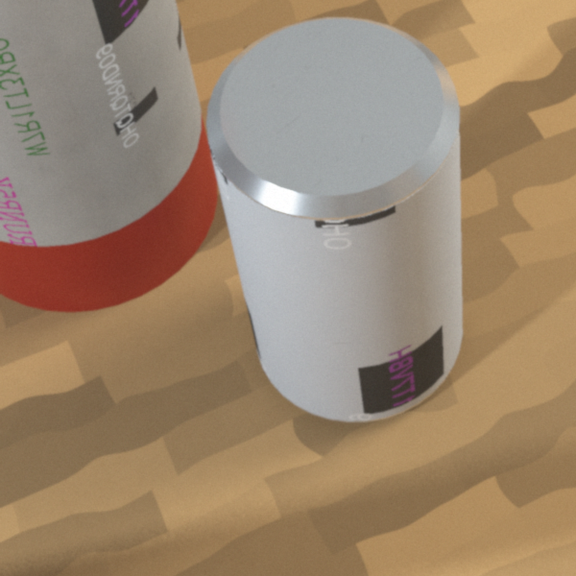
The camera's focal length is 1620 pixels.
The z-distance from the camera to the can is 0.4 m.
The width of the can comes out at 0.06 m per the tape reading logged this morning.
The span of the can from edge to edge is 0.06 m.
